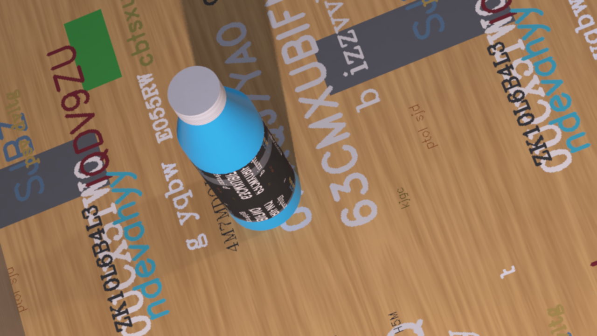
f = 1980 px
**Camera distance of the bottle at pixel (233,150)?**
111cm.

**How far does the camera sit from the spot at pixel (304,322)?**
118.1cm.

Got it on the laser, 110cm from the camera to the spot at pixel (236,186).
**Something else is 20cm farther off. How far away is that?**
130cm.

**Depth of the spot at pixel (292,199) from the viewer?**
115.1cm.

